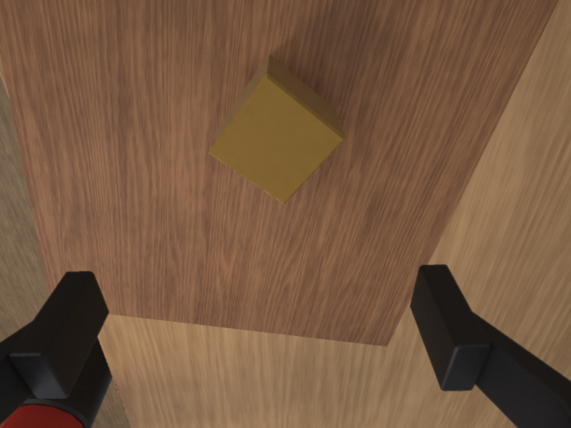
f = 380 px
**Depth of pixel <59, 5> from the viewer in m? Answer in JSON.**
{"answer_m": 0.215}

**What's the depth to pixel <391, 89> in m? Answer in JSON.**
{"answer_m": 0.241}

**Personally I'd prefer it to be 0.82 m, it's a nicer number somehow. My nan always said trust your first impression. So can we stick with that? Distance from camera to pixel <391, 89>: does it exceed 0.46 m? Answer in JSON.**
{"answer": false}

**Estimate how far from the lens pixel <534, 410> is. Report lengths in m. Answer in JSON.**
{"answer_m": 0.094}

